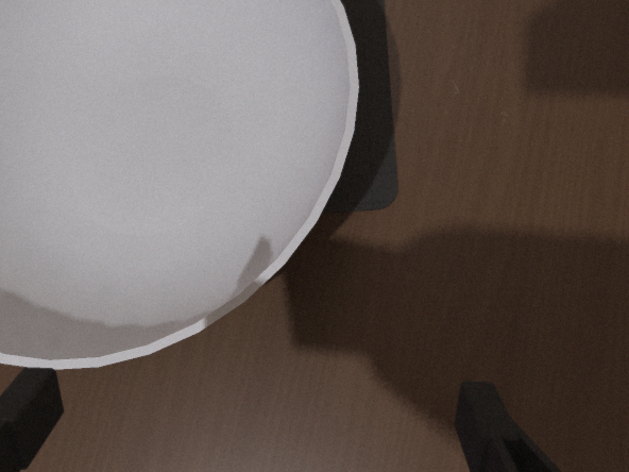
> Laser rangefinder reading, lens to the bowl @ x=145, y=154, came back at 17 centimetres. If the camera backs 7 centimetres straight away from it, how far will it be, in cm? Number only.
24
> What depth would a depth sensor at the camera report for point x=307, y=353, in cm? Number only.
14.9
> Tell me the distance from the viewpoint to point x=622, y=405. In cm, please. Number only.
13.4
